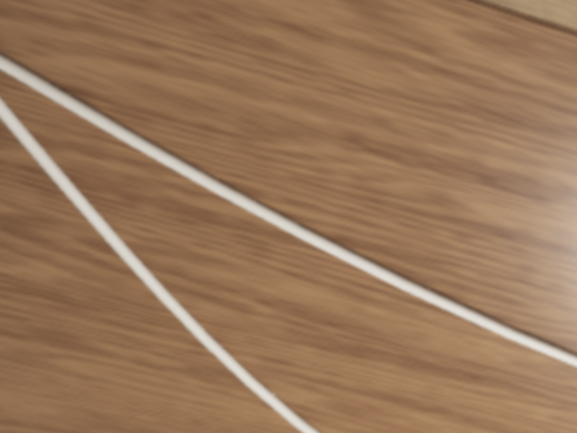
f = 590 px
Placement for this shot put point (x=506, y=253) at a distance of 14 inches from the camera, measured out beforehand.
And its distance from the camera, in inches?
14 inches
